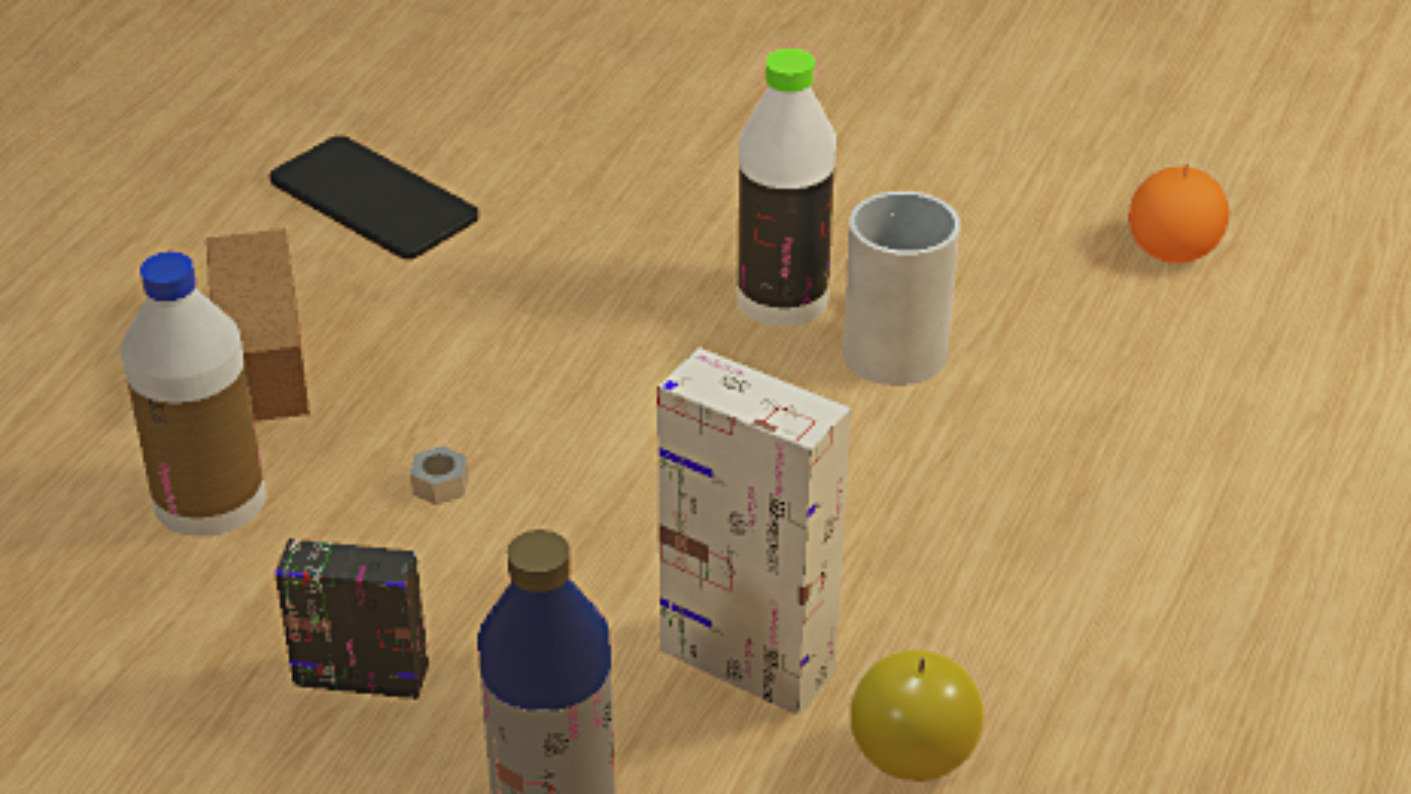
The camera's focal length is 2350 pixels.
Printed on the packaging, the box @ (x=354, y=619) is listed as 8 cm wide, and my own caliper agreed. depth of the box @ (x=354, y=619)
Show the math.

Actual size = 8.0 cm (as stated)
Endpoints: (280, 611), (422, 625)
Size in pixels = sqrt((422 - 280)^2 + (625 - 611)^2) = 143 px
Distance = focal length * actual size / size in pixels = 2350 * 8.0 / 143 = 131.5 cm
